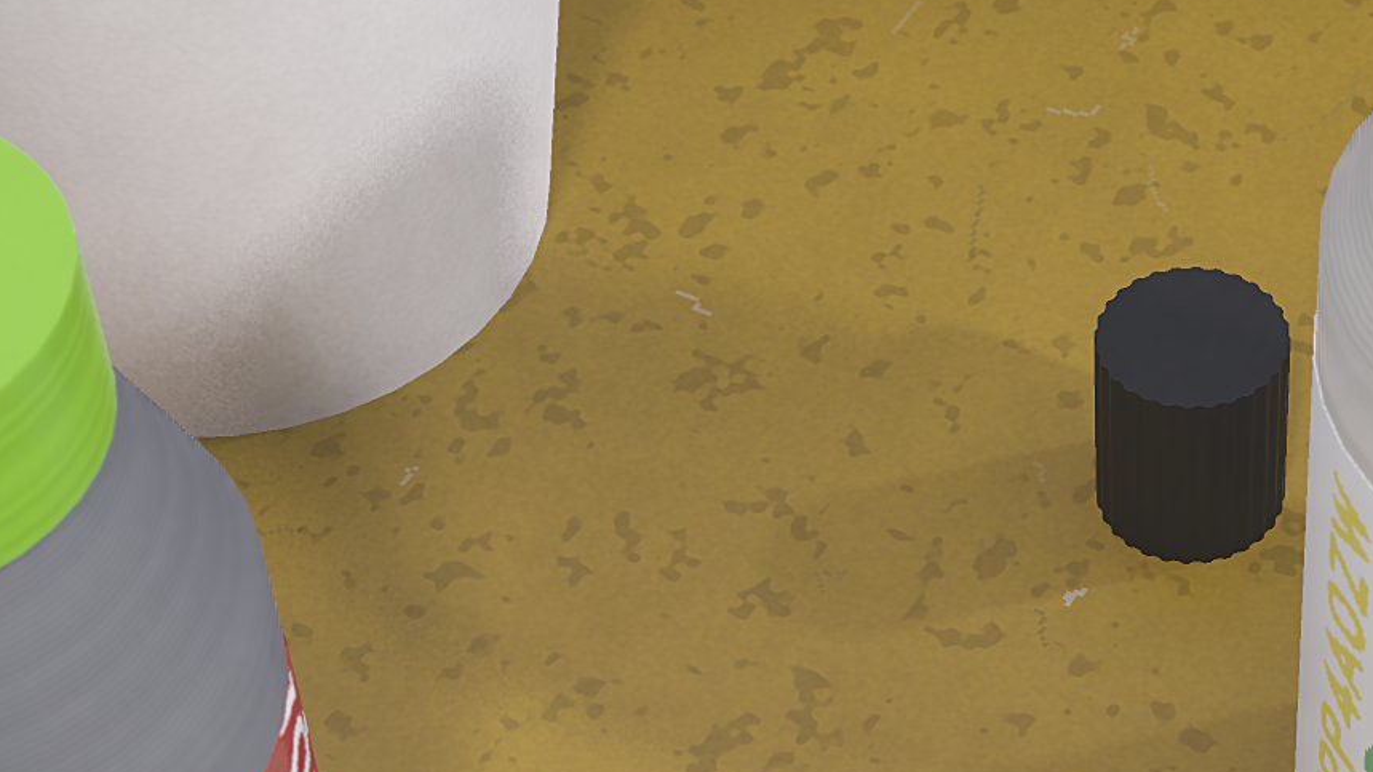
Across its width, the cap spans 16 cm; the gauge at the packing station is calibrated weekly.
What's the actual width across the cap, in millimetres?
I think there's been a mix-up: it looks like 16mm, not 16 cm.
